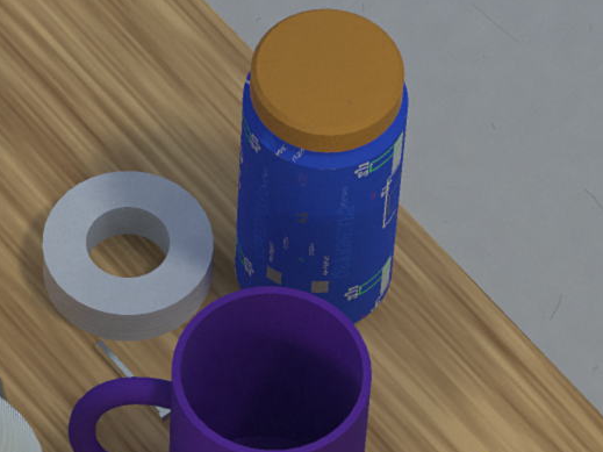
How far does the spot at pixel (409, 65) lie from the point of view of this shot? 9.1 ft.
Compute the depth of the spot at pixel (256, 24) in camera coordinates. 9.1 ft.
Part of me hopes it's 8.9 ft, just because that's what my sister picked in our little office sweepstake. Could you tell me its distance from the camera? 9.1 ft.
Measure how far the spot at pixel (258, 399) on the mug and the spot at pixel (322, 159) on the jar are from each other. 0.3 ft.
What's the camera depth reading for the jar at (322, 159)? 5.7 ft.
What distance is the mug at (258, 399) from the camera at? 5.8 ft.
